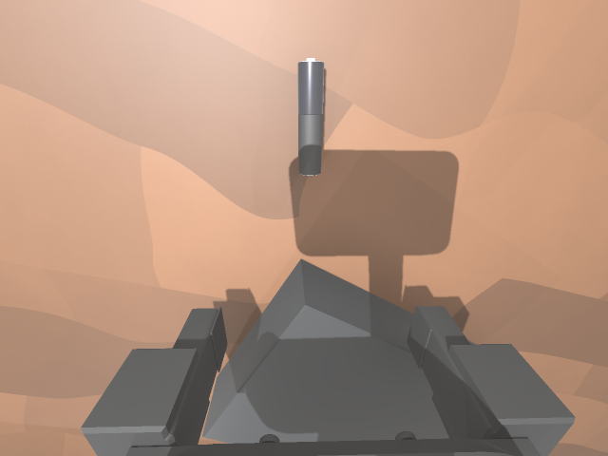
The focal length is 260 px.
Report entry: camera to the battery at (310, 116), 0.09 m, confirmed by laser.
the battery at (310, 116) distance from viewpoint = 0.09 m.
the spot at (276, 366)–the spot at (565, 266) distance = 0.15 m.
